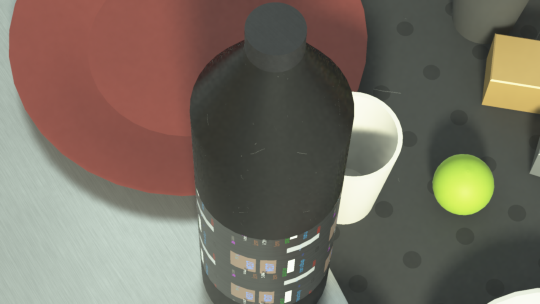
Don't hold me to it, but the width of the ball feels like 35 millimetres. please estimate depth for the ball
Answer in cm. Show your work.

Actual size ≈ 4.2 cm
Endpoints: (435, 170), (490, 198)
Size in the image = √((490 - 435)² + (198 - 170)²) = 62 px
Focal length ≈ 1280 px
Distance = focal length × actual size / size in the image = 1280 × 4.2 / 62 = 86.7 cm
